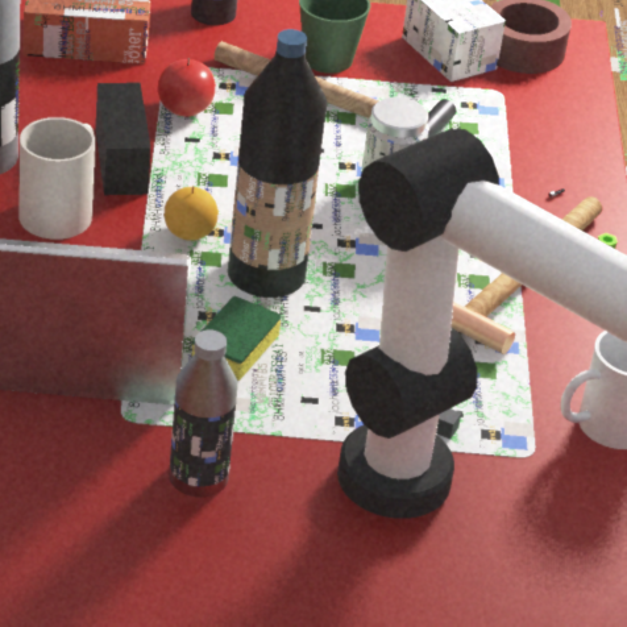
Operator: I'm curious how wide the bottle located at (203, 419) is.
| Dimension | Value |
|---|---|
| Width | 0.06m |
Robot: 0.06m
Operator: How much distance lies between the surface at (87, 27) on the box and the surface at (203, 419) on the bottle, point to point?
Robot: Roughly 0.83m
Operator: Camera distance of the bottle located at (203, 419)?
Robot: Roughly 2.18m
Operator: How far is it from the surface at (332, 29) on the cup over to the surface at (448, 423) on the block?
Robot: Roughly 0.7m
